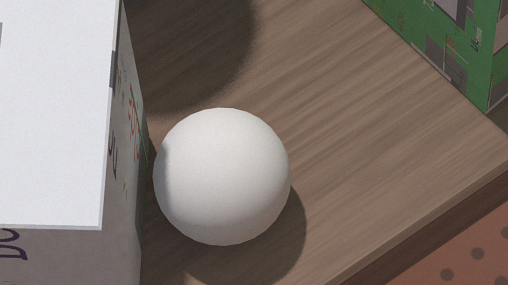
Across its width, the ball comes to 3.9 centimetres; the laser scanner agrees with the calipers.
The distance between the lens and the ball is 62.5 centimetres.
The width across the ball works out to 3.9 centimetres.
